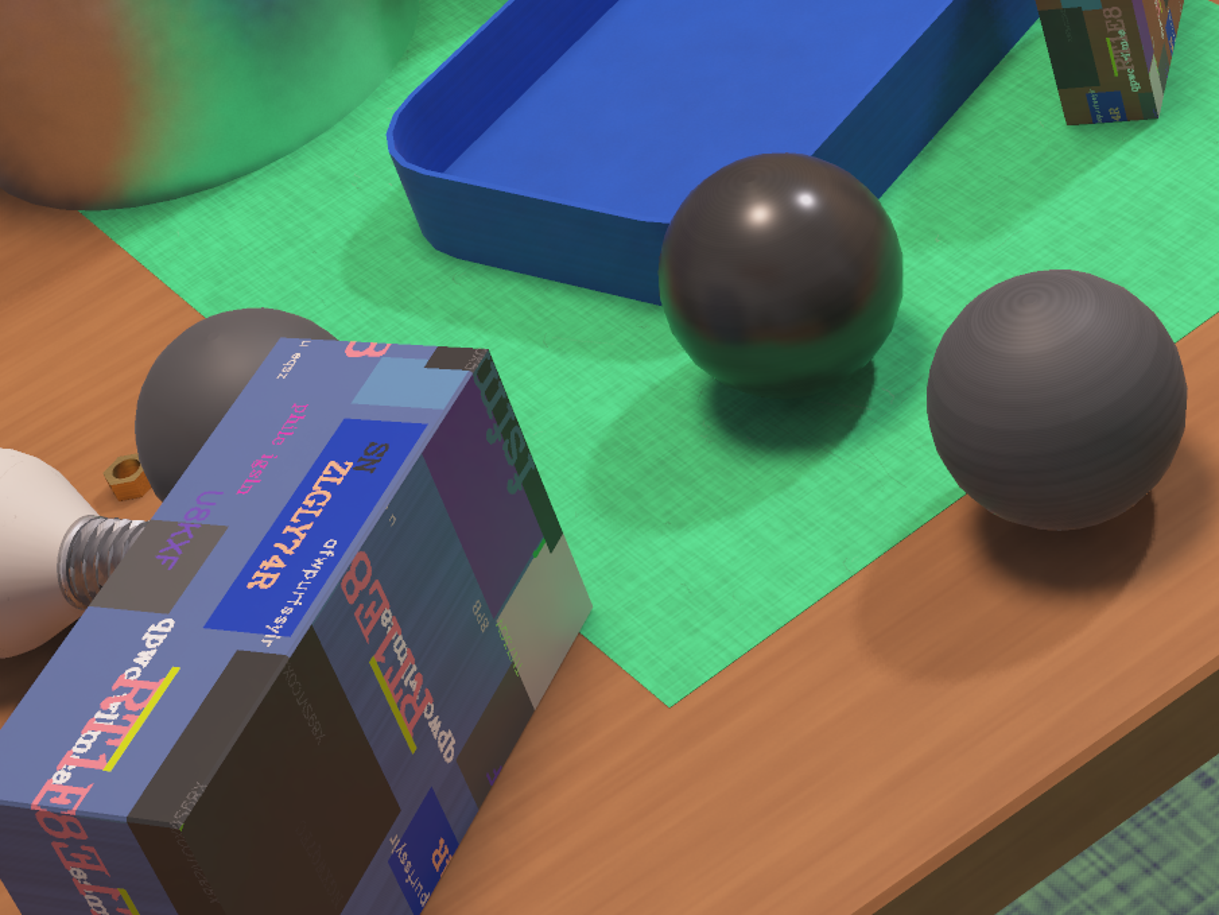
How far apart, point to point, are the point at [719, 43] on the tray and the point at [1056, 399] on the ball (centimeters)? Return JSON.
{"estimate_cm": 30}

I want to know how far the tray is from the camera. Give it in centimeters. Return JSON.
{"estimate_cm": 105.4}

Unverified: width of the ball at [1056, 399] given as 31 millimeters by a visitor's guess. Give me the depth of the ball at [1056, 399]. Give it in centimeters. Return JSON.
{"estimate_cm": 79}

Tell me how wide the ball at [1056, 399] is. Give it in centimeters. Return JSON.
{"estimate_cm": 6.5}

